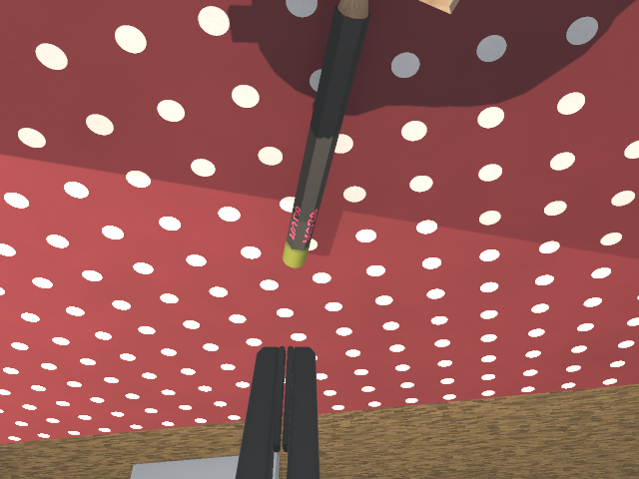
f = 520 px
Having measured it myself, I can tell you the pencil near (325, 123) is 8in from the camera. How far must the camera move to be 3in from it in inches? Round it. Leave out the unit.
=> 5
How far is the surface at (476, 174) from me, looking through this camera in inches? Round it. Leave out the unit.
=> 9
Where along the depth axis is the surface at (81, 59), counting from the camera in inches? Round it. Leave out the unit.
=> 8
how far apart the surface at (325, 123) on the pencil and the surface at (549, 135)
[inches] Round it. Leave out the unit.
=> 4
